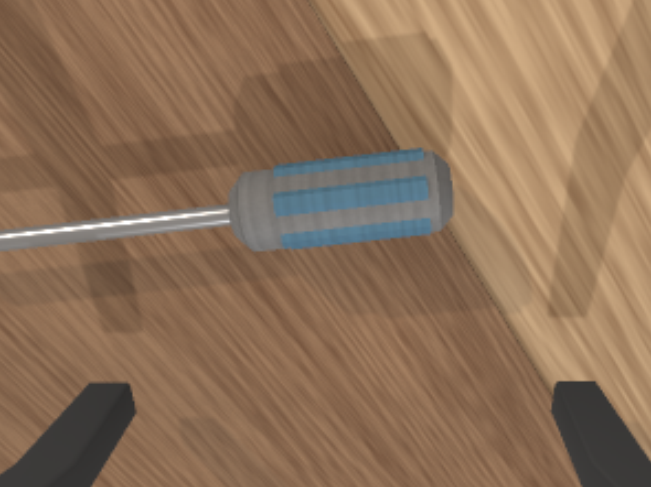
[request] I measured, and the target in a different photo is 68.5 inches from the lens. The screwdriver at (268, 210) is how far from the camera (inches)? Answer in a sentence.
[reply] The range from the camera to the screwdriver at (268, 210) is 4.5 inches.
